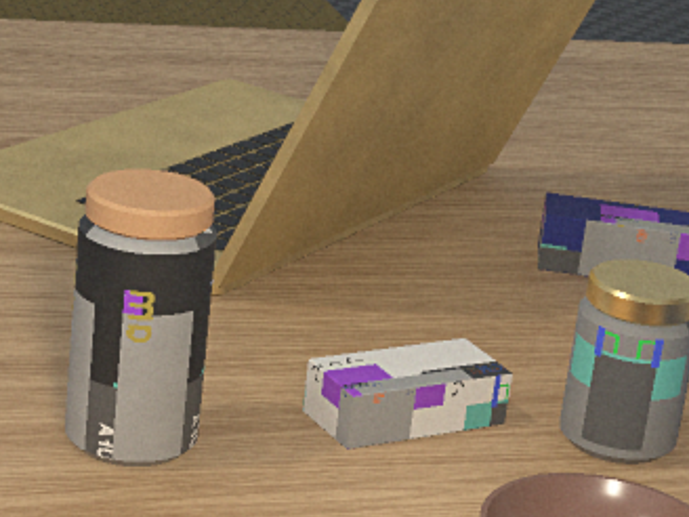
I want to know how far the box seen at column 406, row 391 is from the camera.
approx. 1068 millimeters
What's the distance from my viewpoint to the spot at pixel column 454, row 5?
approx. 1215 millimeters
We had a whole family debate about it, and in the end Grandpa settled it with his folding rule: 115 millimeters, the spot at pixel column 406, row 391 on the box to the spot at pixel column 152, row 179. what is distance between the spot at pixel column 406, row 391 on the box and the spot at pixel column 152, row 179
115 millimeters
